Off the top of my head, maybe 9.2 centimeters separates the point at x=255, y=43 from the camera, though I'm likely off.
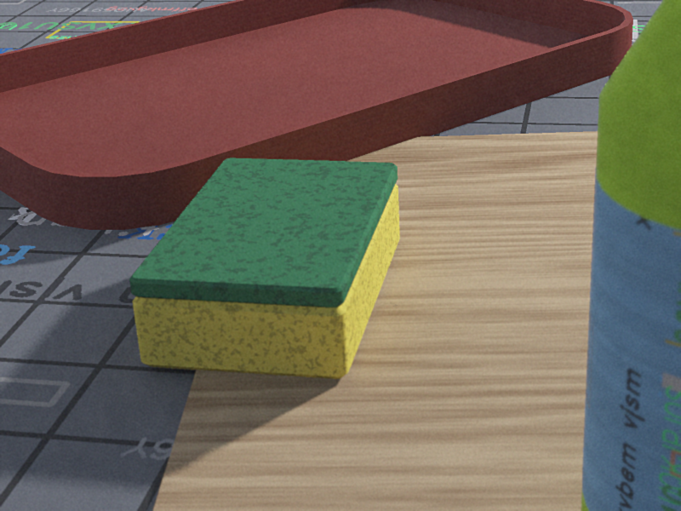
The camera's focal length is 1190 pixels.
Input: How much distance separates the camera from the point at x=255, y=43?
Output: around 63.2 centimeters
